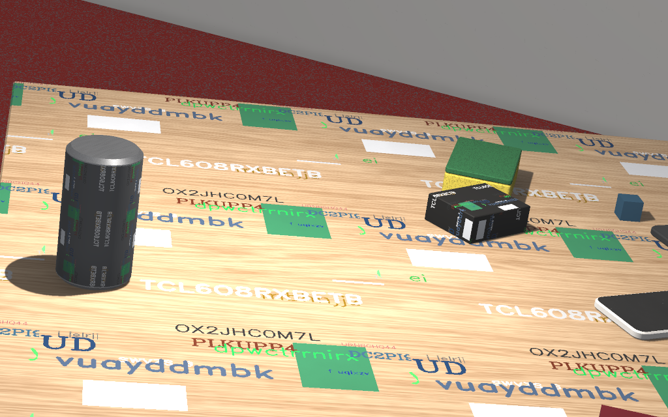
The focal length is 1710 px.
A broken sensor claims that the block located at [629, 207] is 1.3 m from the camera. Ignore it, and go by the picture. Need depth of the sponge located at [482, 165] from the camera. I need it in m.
1.81 m
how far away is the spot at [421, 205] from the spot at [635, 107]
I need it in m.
3.11 m
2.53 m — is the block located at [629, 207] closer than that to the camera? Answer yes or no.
Yes
